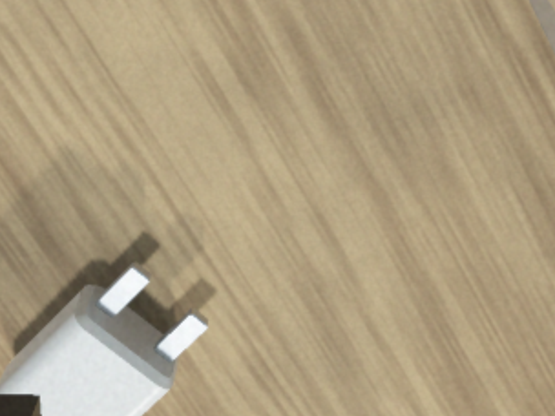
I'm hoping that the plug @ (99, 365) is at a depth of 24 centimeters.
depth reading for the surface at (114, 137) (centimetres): 30
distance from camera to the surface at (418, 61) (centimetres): 28.5
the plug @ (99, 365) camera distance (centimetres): 30.6
